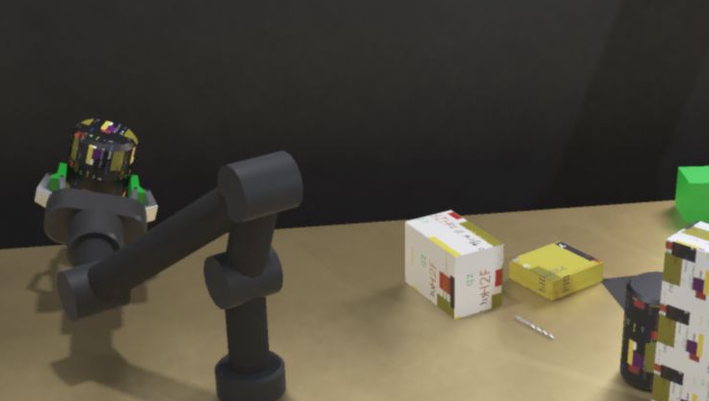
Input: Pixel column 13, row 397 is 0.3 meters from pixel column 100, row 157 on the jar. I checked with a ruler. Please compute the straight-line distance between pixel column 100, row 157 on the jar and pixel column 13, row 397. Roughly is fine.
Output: 0.3 meters
